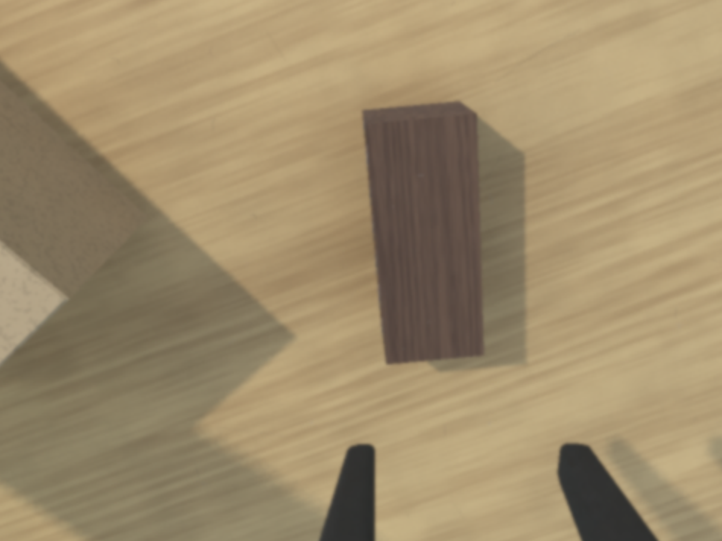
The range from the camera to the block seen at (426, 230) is 23cm.
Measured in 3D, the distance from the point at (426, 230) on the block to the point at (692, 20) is 13cm.
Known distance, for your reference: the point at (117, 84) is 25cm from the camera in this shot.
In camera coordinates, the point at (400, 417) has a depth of 30cm.
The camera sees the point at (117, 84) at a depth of 25cm.
